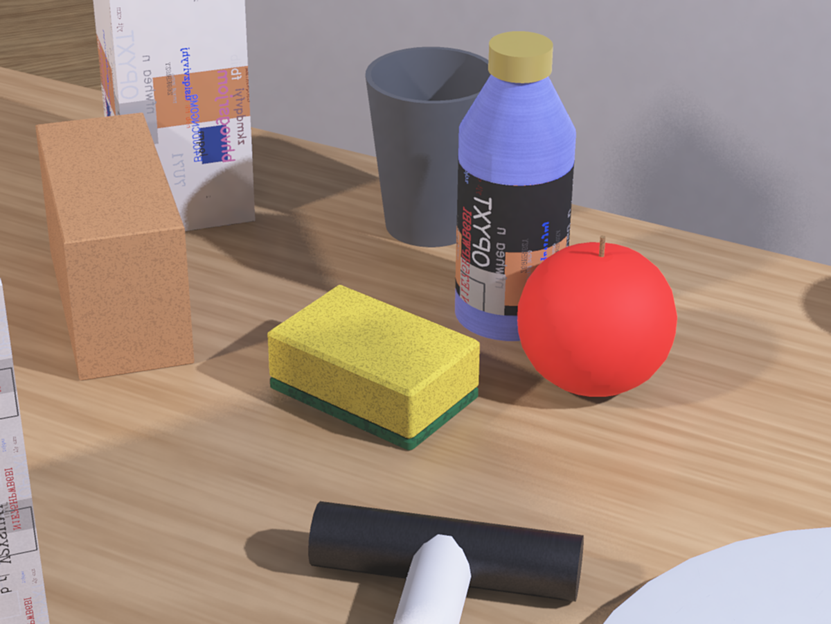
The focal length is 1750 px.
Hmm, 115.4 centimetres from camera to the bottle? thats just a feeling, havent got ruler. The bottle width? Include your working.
Depth ≈ 84.6 cm
Endpoints: (458, 183), (572, 188)
Apparent span = √((572 - 458)² + (188 - 183)²) = 114 px
Real span = depth × apparent span / focal length = 84.6 × 114 / 1750 = 5.5 cm
